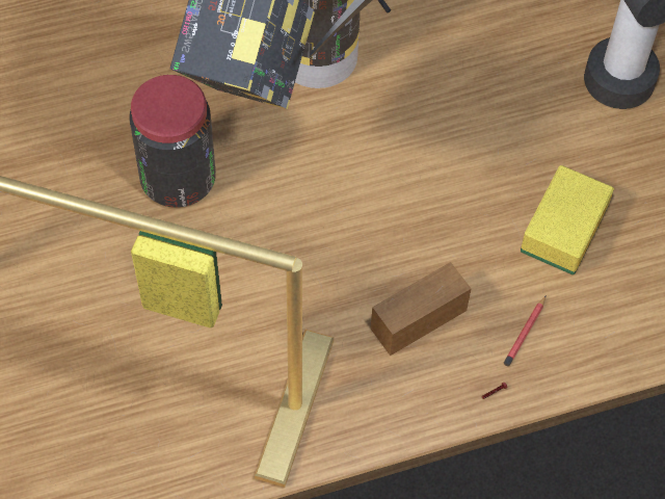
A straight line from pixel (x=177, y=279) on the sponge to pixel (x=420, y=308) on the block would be 0.31 meters long.
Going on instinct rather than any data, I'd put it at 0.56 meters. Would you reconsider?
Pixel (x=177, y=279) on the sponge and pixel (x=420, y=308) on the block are 0.31 meters apart.
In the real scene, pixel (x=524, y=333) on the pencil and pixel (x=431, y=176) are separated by 0.2 meters, point to point.
